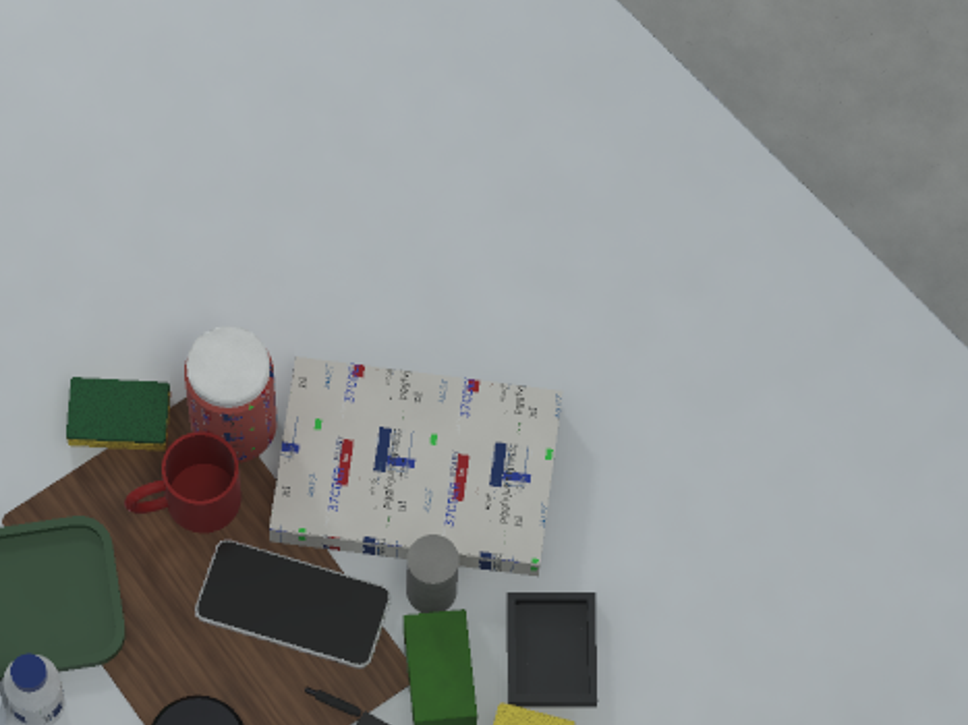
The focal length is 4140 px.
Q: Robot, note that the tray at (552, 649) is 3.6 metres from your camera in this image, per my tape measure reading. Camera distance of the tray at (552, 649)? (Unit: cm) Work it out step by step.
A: Depth ≈ 360.0 cm, as given
So the depth is 360.0 cm.
